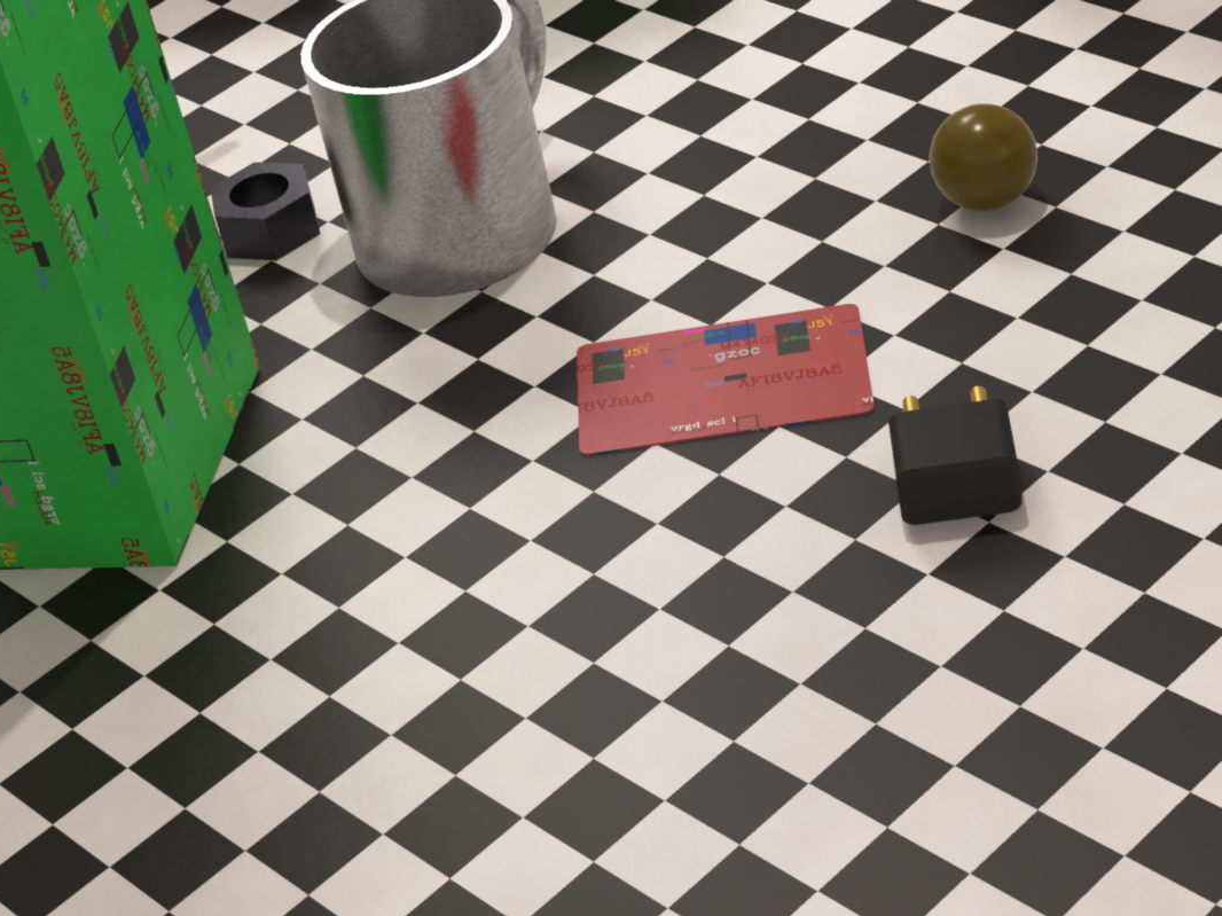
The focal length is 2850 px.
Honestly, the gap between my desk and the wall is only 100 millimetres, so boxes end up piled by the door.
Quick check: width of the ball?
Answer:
32 millimetres
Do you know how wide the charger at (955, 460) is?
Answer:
32 millimetres
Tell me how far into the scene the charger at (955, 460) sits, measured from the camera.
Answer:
762 millimetres
